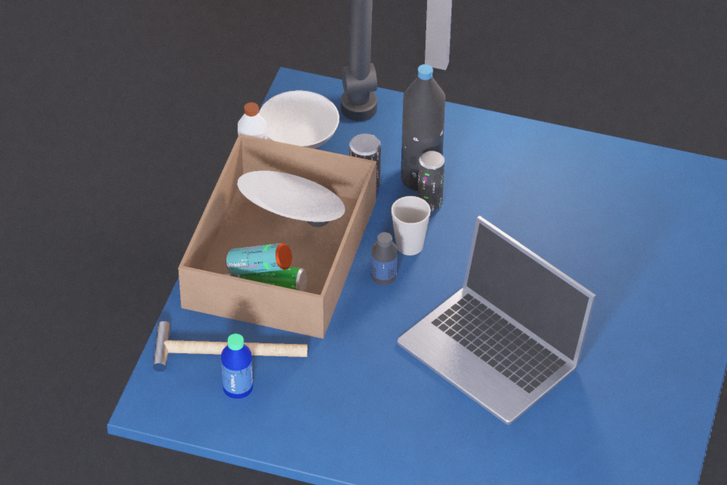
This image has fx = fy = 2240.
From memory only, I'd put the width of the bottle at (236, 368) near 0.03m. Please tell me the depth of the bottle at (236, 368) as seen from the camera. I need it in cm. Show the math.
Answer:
Actual size: about 5.7 cm
Endpoints: (222, 367), (251, 365)
Apparent size = sqrt((251 - 222)^2 + (367 - 365)^2) = 29 px
Depth = focal length * actual size / apparent size = 2240 * 5.7 / 29 = 440.3 cm
